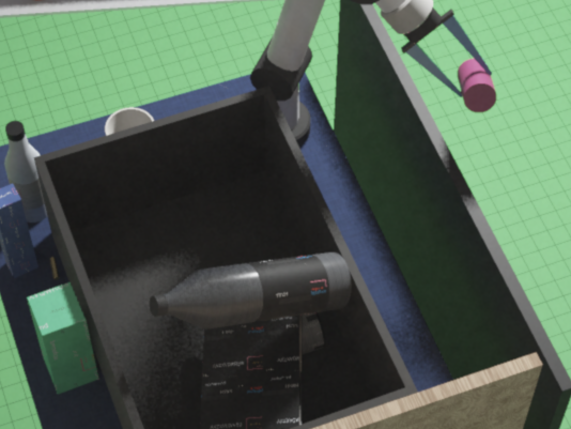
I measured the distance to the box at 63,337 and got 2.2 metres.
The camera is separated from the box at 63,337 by 2.2 metres.
